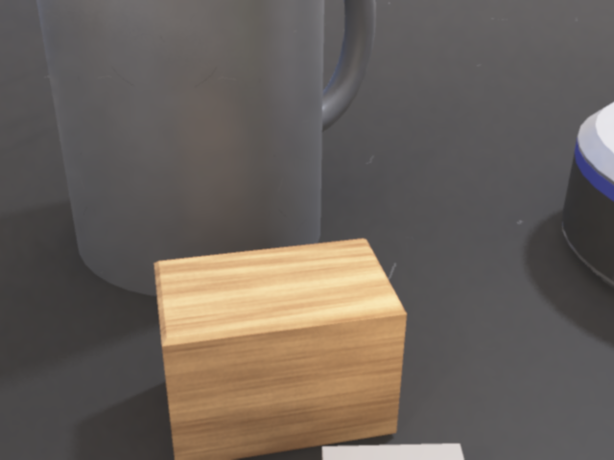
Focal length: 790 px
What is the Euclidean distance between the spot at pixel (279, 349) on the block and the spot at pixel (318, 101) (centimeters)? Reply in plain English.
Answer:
Roughly 8.3 centimetres.
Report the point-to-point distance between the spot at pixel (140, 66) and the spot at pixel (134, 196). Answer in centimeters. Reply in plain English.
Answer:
It comes to 3.4 centimetres.
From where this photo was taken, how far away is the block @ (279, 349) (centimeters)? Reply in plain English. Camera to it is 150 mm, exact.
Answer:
Based on your figure, 15 centimetres.
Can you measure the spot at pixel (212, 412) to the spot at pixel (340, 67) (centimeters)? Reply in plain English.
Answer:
14.4 centimetres
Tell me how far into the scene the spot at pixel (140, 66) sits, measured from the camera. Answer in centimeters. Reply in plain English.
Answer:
18 centimetres from the camera.
